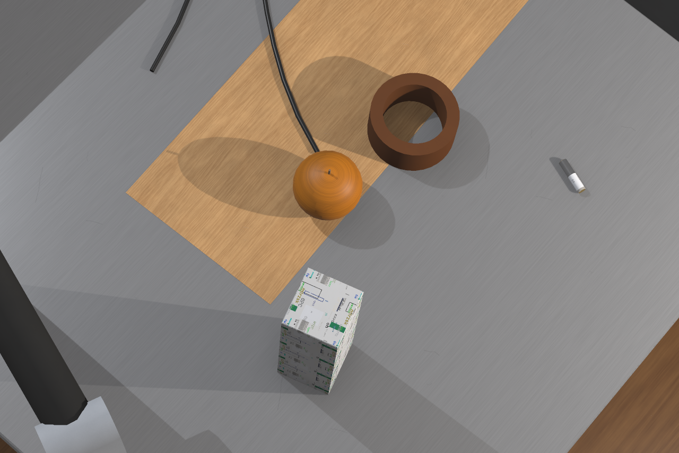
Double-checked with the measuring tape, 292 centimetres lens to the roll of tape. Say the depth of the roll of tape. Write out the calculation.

Depth ≈ 292.0 cm, as given
Answer: 292.0 cm
